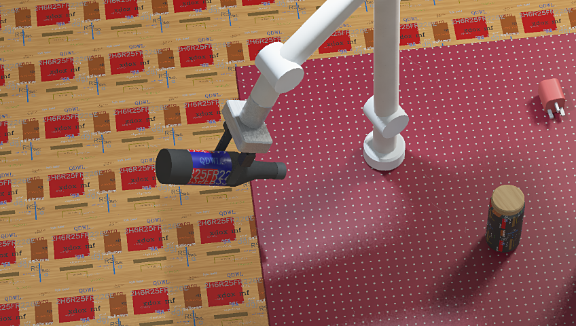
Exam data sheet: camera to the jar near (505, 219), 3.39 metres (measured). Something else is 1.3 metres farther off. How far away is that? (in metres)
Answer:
4.69 metres.
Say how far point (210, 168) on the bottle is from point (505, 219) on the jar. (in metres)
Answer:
Approx. 0.45 metres.
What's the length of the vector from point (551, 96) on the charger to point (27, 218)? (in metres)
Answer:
Approx. 1.08 metres.
